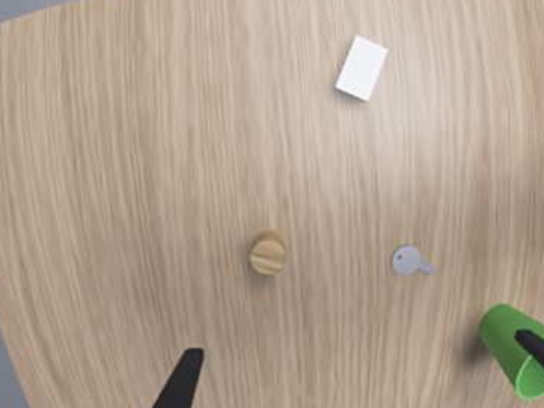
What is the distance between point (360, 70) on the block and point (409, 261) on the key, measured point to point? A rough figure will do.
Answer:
roughly 7 in
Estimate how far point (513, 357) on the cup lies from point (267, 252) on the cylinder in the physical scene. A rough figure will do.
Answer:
roughly 9 in
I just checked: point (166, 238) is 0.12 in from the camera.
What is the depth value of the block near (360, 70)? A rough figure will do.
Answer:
roughly 11 in
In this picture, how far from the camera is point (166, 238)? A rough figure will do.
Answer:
That 0.12 in doesn't fit this picture. I'd estimate 13 in.
